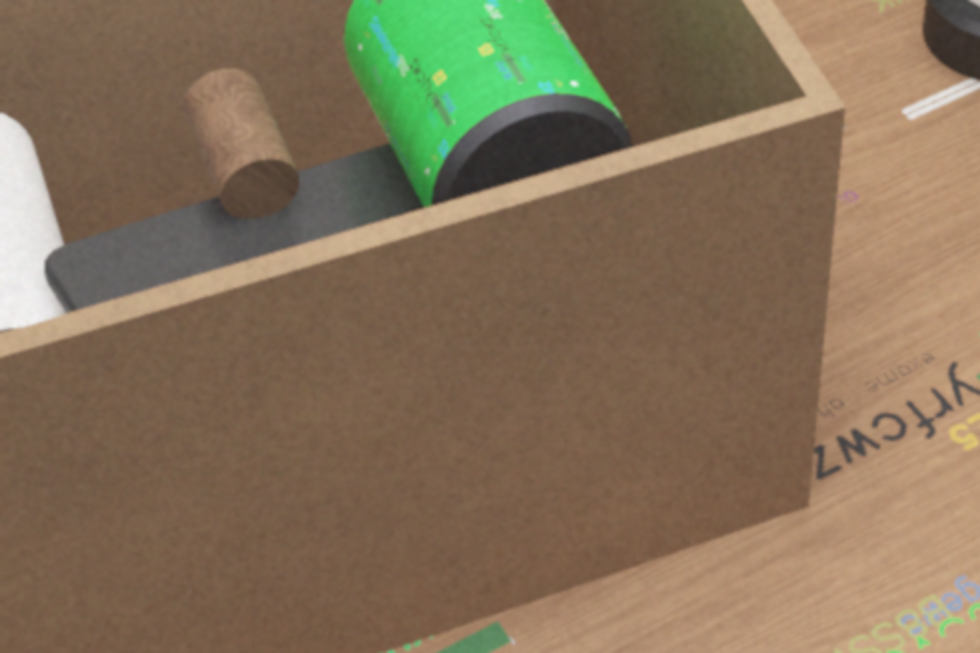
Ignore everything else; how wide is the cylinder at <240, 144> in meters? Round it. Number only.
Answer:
0.03
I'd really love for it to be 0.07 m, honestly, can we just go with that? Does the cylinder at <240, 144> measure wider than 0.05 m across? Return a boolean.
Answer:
False
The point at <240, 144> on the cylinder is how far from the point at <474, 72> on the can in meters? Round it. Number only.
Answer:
0.09
